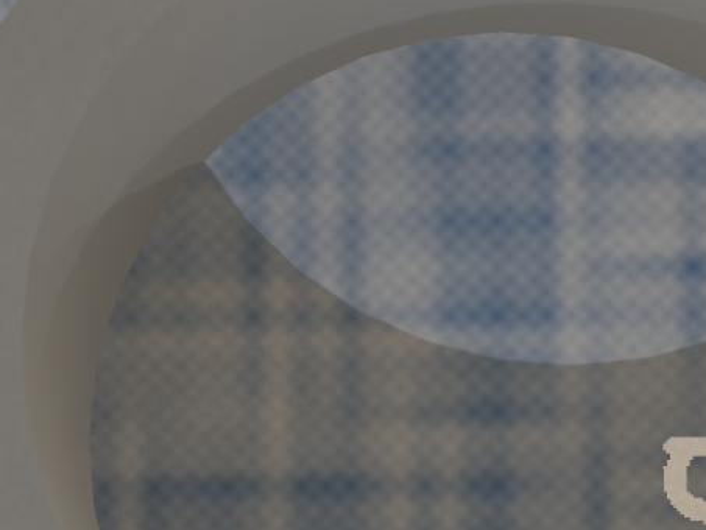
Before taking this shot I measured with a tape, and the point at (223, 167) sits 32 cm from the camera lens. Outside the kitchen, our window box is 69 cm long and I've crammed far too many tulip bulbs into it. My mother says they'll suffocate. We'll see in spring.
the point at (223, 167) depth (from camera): 32 cm
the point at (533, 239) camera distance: 31.8 cm
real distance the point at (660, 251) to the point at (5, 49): 6.4 cm
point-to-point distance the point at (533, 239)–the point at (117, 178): 3.8 cm
